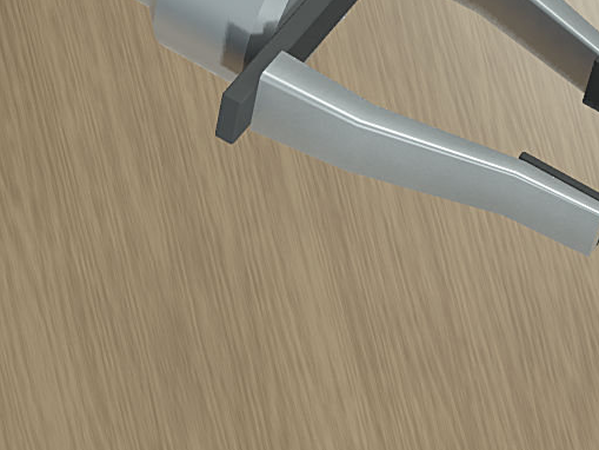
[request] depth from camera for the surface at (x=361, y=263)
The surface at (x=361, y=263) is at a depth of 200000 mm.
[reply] That 200000 mm doesn't fit this picture. I'd estimate 1257 mm.
